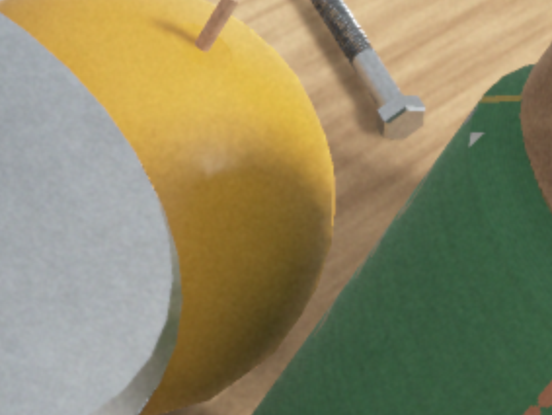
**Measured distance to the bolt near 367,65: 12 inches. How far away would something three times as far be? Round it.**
36 inches

